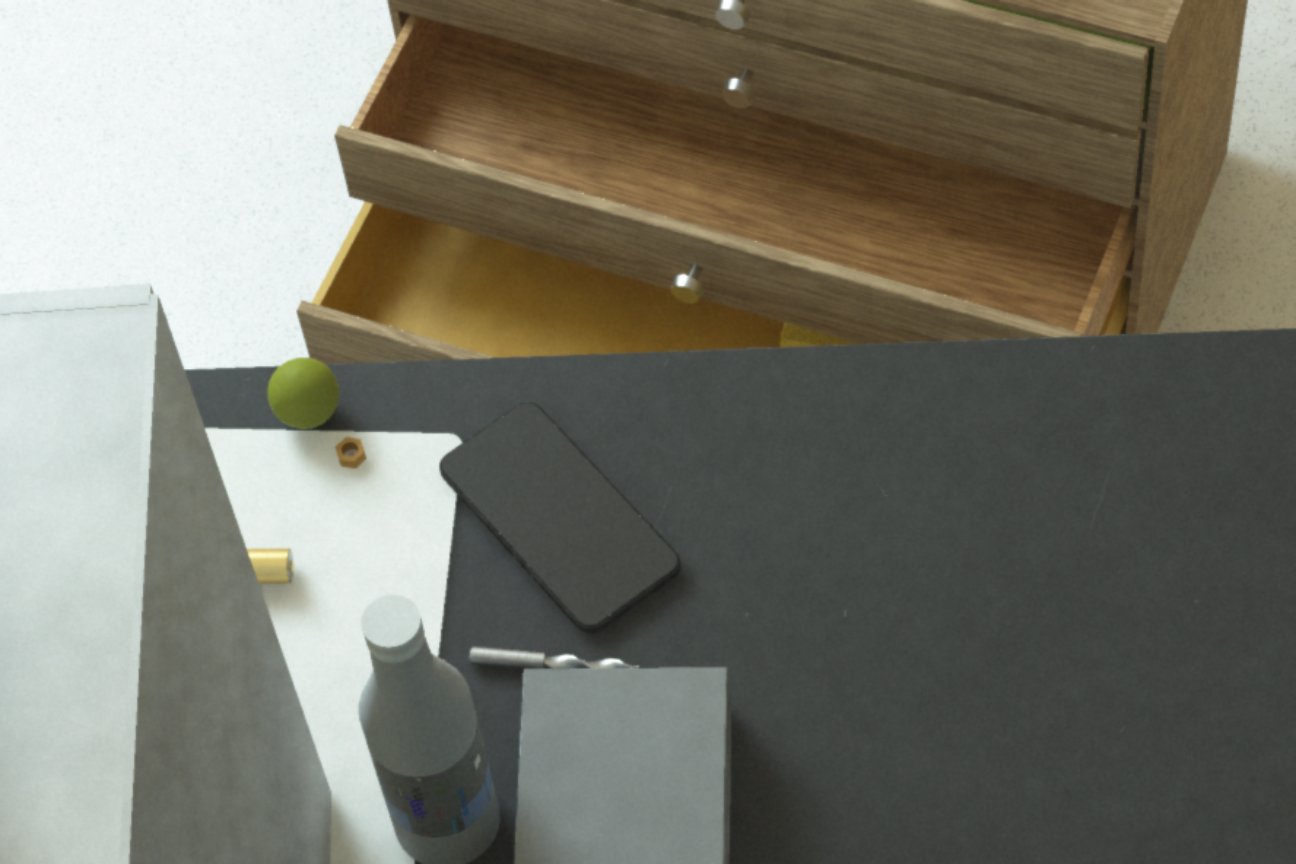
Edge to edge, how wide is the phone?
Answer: 0.07 m.
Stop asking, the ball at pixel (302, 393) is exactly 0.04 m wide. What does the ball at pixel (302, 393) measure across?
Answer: 0.04 m.
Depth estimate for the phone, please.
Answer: 1.82 m.
